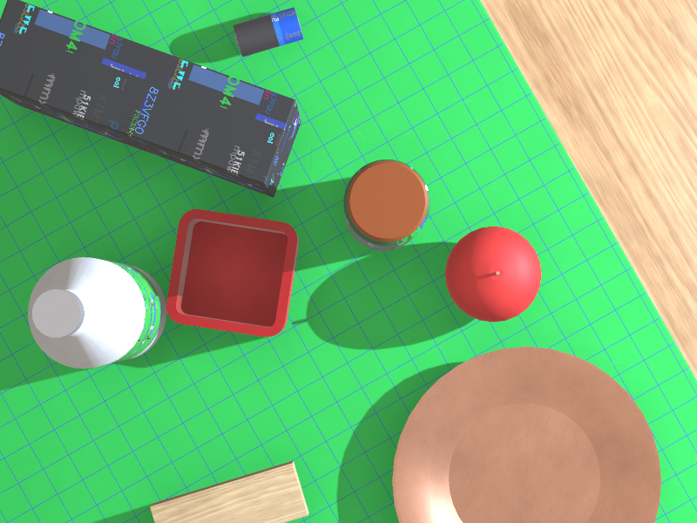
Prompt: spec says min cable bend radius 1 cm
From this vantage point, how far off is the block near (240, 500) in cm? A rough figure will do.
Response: 139 cm

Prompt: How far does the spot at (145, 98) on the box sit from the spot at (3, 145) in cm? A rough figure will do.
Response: 20 cm

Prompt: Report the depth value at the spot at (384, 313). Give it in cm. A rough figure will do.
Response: 142 cm

